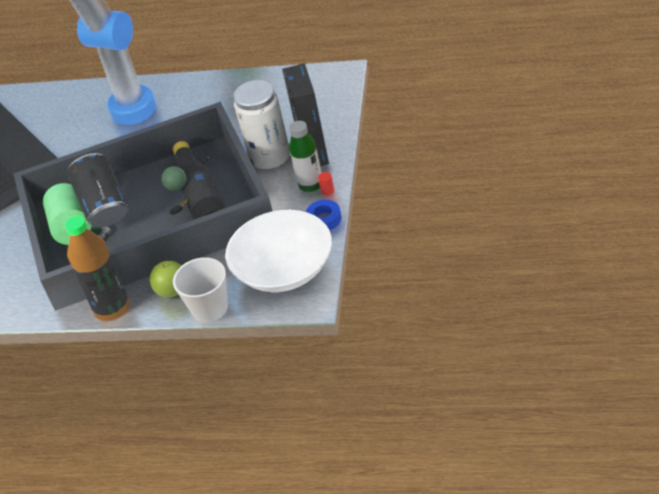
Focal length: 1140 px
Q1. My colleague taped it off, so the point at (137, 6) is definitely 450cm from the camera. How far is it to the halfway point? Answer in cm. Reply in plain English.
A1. That would be 225cm.

